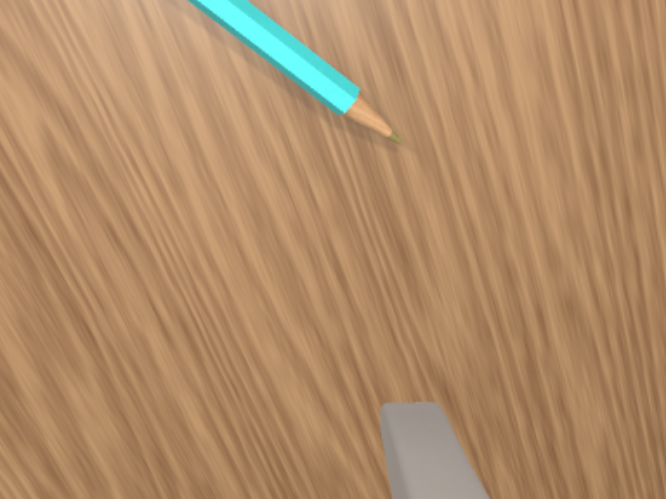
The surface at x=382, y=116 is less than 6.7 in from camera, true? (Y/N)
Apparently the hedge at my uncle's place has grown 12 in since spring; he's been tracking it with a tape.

N

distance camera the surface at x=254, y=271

10.8 in

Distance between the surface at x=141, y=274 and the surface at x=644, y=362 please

6.4 in

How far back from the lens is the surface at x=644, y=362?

12 in

